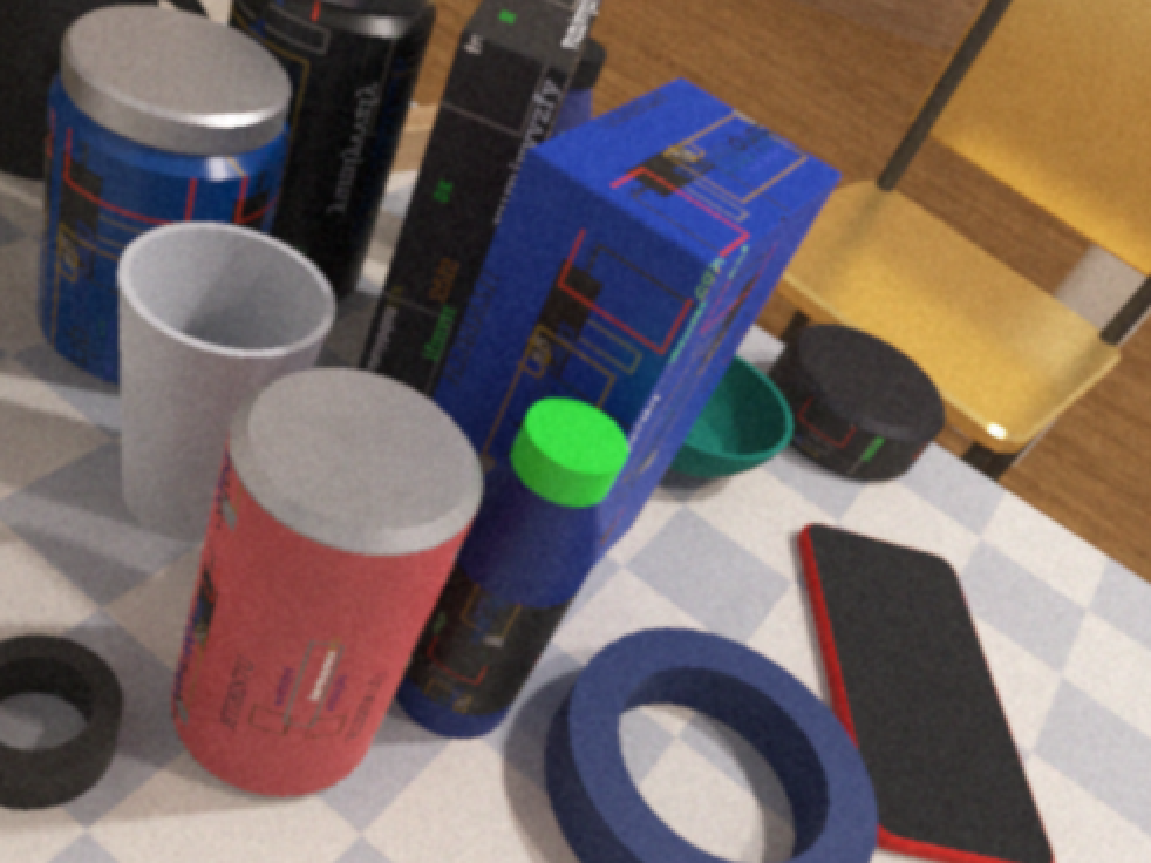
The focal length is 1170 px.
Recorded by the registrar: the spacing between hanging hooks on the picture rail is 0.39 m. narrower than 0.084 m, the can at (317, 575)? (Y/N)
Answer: Y
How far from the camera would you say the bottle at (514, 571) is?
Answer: around 0.334 m
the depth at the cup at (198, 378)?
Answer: around 0.353 m
